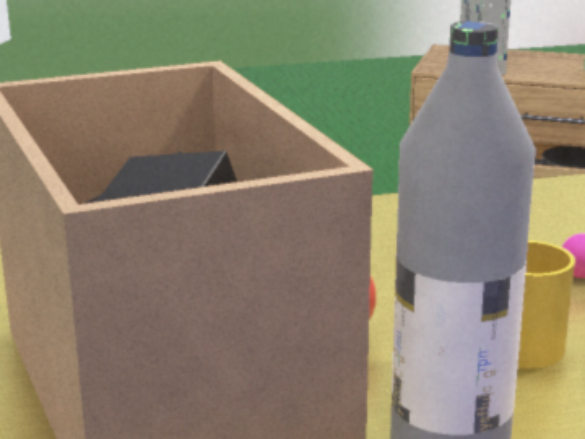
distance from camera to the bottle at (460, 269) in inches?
29.7

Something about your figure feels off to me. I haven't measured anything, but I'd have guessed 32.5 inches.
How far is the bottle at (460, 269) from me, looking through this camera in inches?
29.7

